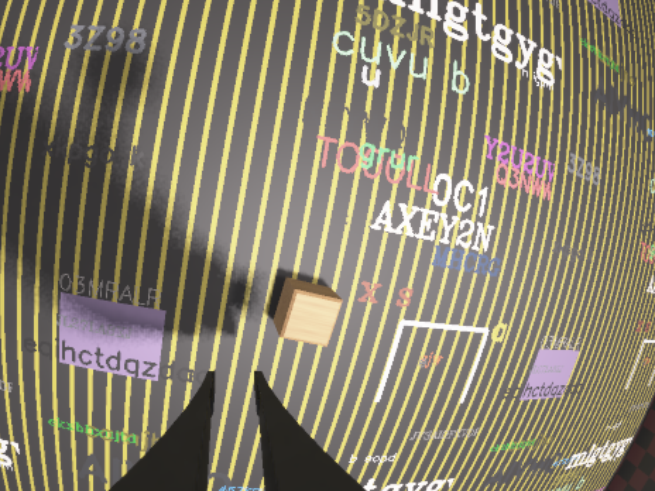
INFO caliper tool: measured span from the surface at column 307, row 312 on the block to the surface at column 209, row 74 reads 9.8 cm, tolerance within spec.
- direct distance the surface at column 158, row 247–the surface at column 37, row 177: 5.9 cm
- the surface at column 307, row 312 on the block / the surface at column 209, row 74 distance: 9.8 cm
